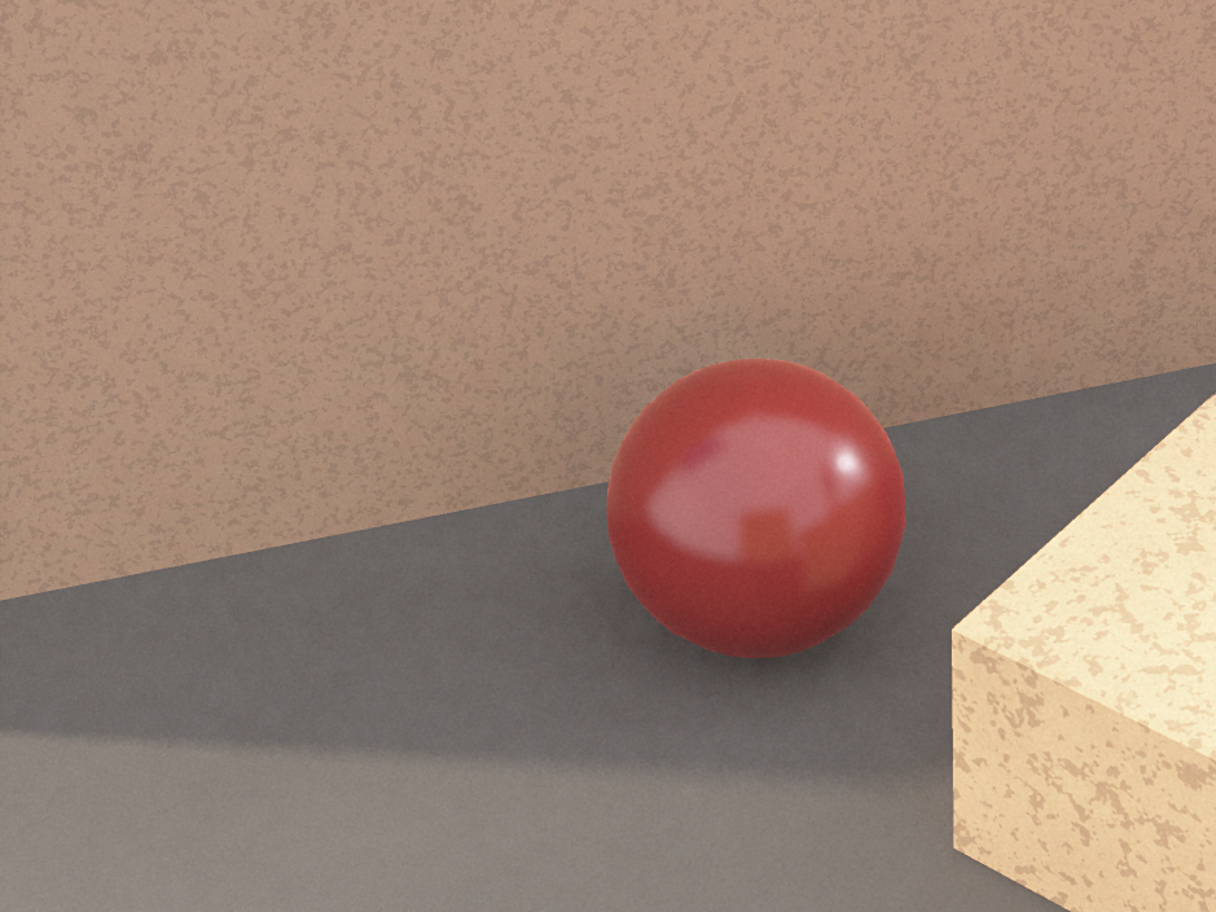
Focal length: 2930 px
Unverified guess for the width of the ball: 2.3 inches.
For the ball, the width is 1.6 inches.
